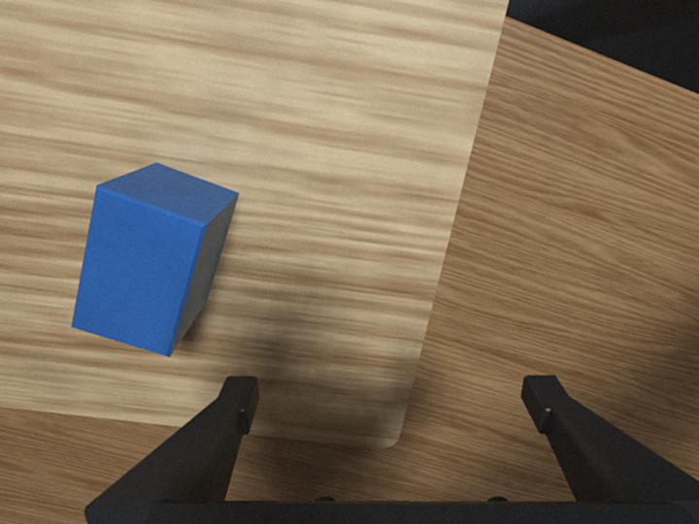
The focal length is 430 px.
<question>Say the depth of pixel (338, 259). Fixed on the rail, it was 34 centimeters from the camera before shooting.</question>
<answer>34 centimeters.</answer>
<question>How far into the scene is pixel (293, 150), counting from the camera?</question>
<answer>30.9 centimeters.</answer>
